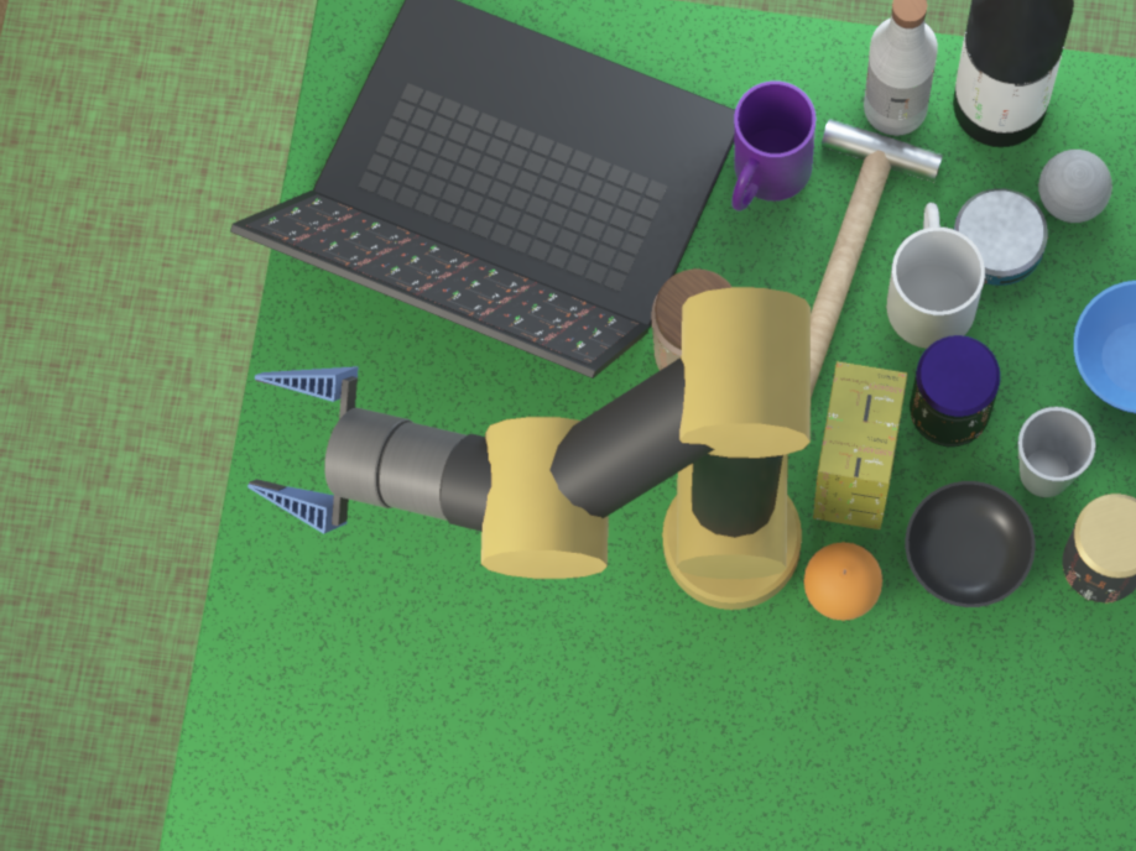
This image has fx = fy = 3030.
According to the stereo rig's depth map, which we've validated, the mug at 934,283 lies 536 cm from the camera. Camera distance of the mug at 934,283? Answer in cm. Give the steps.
Distance from the camera = 536.0 cm (as stated)
So the depth is 536.0 cm.
